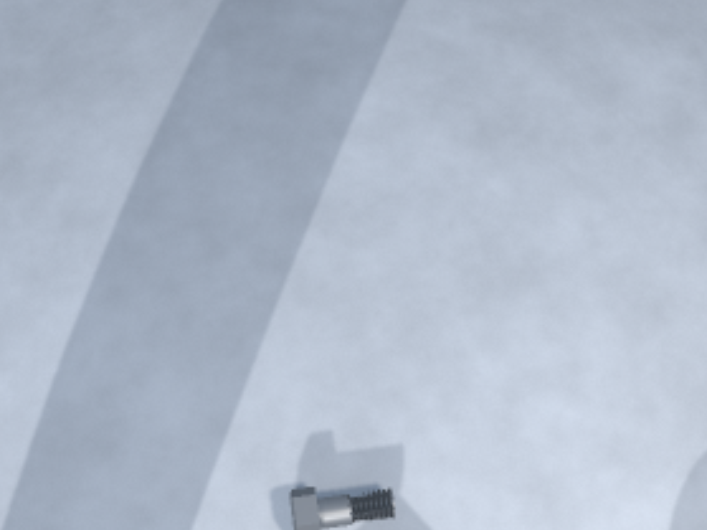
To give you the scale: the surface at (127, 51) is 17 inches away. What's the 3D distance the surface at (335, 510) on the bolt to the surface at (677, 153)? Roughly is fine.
Approximately 10 inches
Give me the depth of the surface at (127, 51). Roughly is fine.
17 inches
